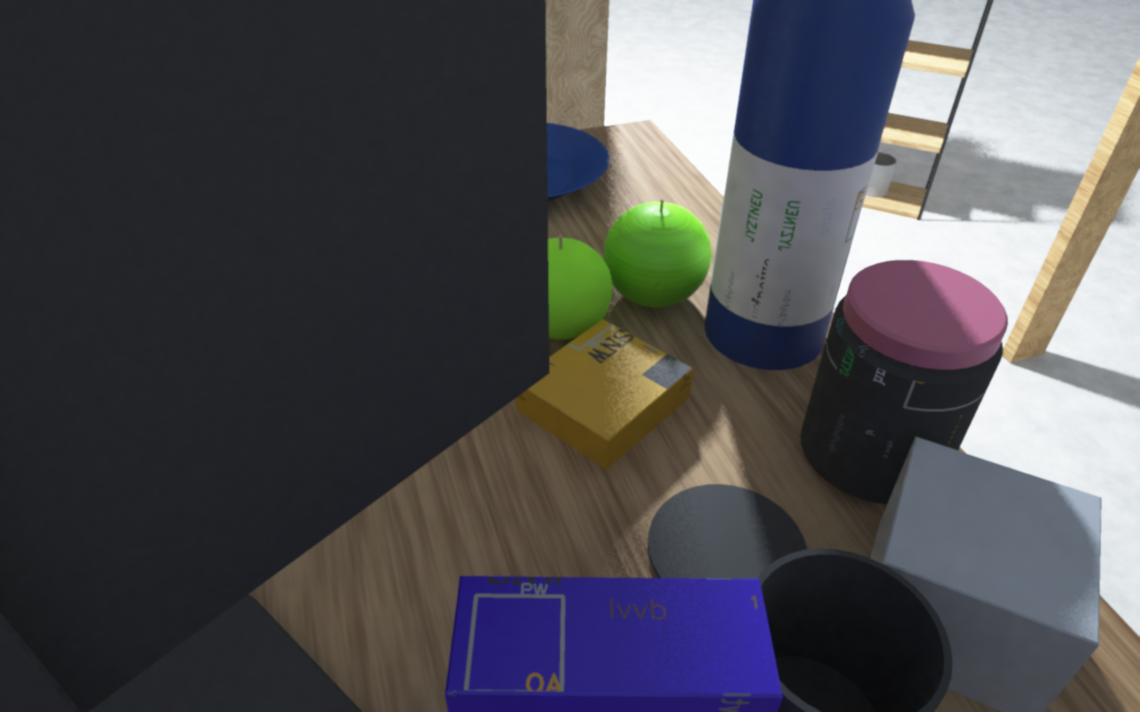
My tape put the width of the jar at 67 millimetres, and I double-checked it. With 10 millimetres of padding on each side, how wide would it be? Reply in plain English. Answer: That would be 87 millimetres.
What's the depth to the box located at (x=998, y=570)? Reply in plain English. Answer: 284 millimetres.
